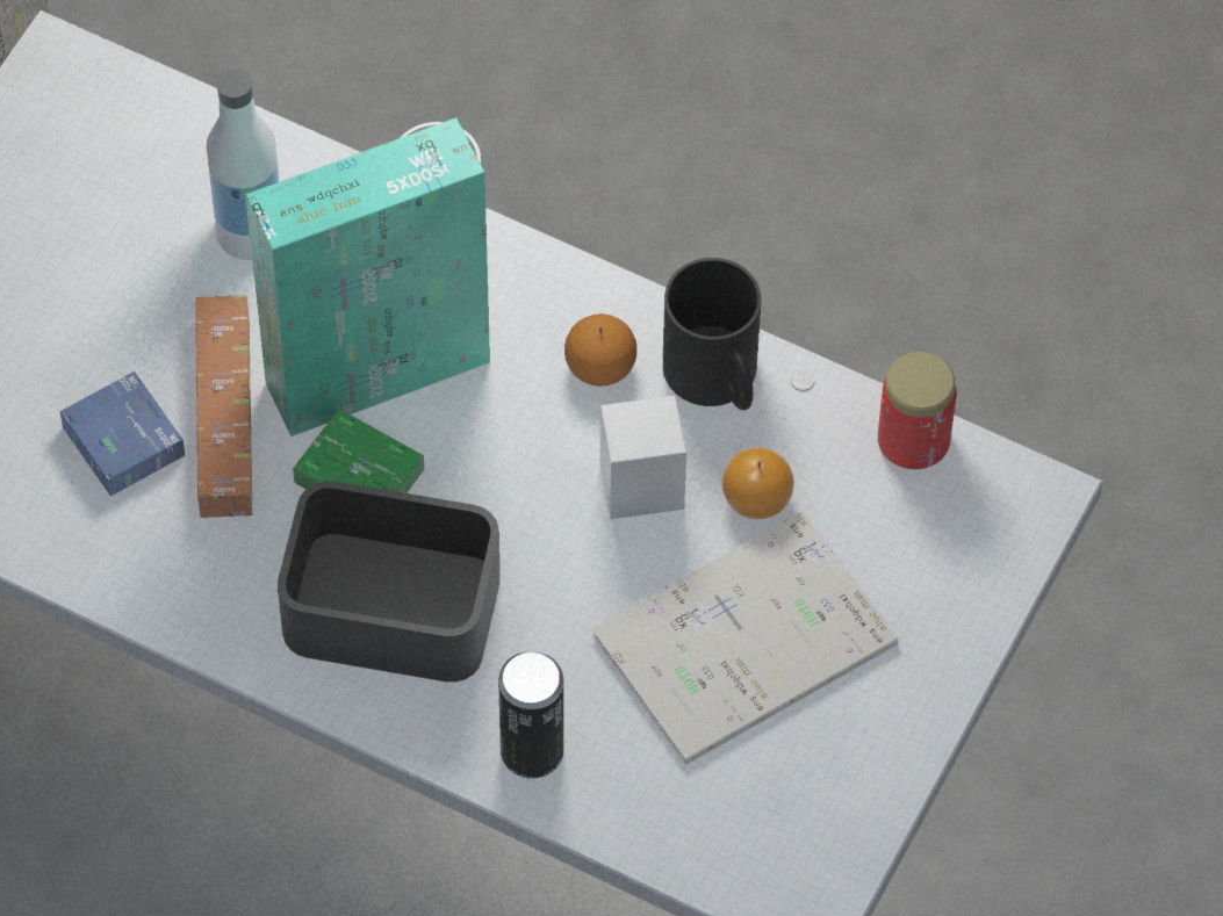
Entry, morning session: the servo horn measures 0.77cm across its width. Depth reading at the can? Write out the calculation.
Real span ≈ 5.2 cm
Endpoints: (500, 715), (563, 715)
Span in the image = 563 − 500 = 63 px
Focal length ≈ 4840 px
Distance = focal length × real span / span in the image = 4840 × 5.2 / 63 = 399.5 cm
